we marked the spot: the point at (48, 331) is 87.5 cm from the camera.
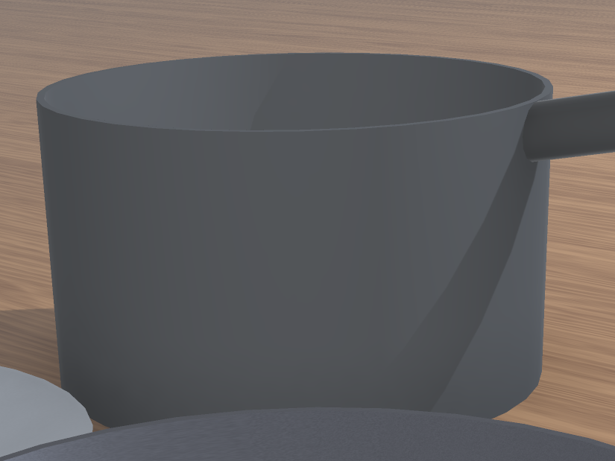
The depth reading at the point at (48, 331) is 87.5 cm.
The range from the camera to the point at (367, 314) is 68.2 cm.
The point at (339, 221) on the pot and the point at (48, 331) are 26.2 cm apart.
